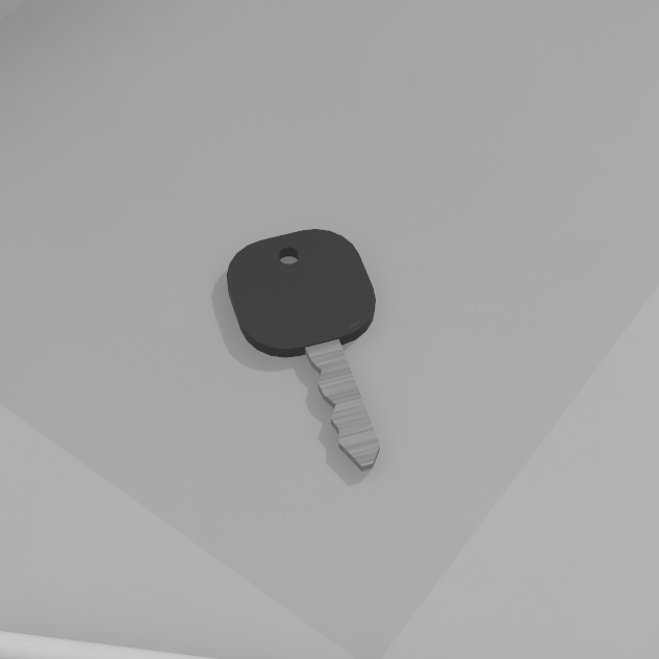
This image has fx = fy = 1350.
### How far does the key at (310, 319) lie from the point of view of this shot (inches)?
9.7 in.

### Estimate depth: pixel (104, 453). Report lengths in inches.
9.2 in.

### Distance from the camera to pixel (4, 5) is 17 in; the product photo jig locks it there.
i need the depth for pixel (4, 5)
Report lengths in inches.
17 in.

